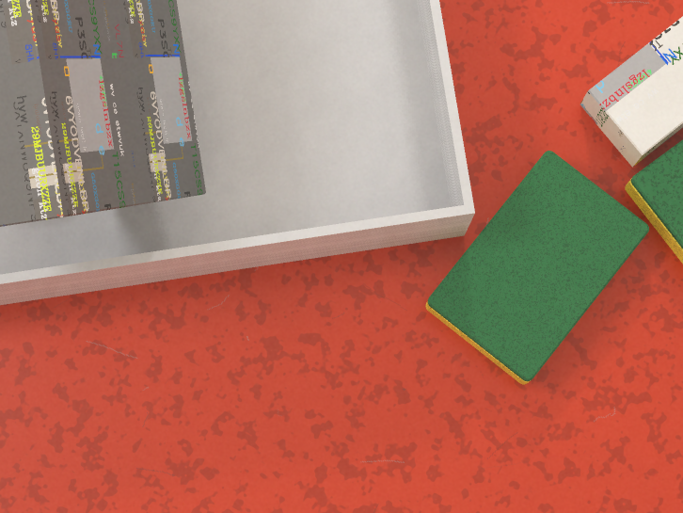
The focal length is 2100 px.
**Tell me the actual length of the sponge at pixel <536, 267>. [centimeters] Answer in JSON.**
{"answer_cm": 11}

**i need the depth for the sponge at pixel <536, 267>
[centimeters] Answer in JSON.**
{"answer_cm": 113.9}

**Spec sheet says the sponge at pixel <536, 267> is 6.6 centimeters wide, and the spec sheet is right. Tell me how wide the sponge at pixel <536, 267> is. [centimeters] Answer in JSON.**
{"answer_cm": 6.6}

